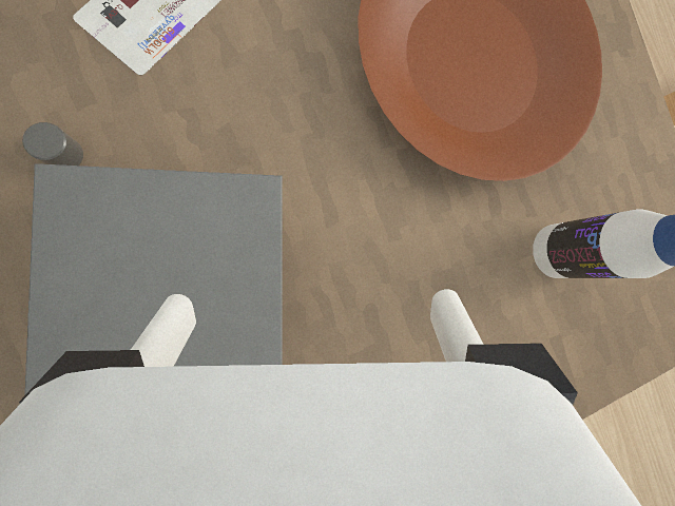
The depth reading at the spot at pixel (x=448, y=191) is 11.6 inches.
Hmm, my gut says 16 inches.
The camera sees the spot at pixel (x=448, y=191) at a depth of 11.6 inches.
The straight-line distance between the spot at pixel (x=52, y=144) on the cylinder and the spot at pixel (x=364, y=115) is 7.7 inches.
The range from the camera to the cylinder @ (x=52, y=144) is 8.5 inches.
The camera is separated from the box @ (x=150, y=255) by 7.2 inches.
